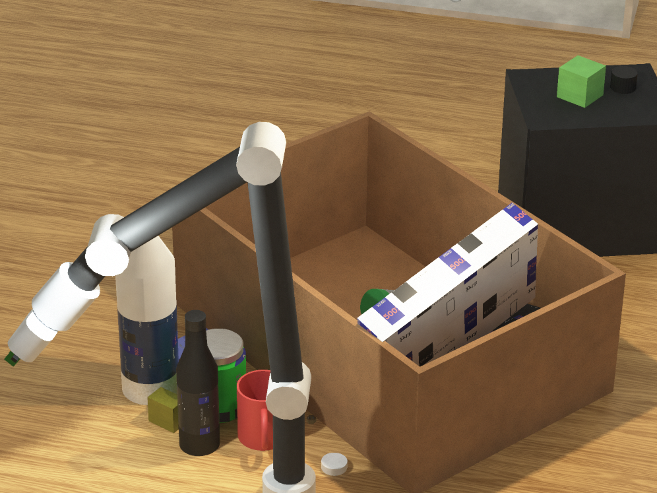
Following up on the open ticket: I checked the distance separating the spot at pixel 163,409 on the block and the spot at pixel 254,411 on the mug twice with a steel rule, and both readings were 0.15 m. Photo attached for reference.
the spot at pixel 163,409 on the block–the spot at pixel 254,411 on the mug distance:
0.15 m
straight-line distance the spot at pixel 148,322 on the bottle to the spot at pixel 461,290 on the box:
0.47 m
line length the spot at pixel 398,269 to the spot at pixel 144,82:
0.8 m
